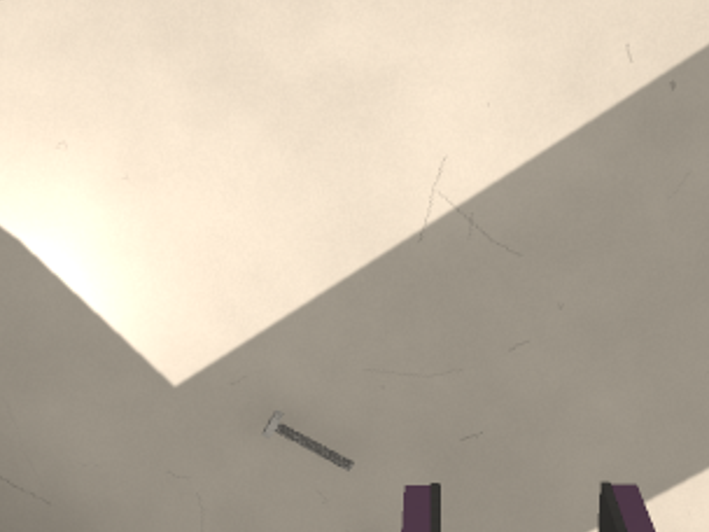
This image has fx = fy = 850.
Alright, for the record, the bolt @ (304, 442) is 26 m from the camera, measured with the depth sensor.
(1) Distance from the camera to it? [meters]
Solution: It looks closer to 0.221 m, so I'd double-check that 26 m.
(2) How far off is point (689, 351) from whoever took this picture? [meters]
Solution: I'd estimate 0.209 m.
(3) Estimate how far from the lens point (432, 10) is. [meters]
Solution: Its depth is about 0.192 m.
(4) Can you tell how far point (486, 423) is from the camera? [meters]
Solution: The depth is 0.22 m.
